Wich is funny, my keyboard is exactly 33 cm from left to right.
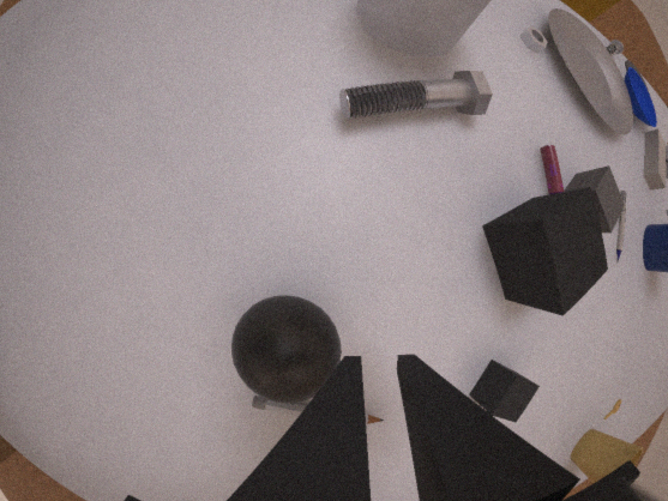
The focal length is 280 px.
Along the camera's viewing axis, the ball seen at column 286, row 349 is 11 cm out.
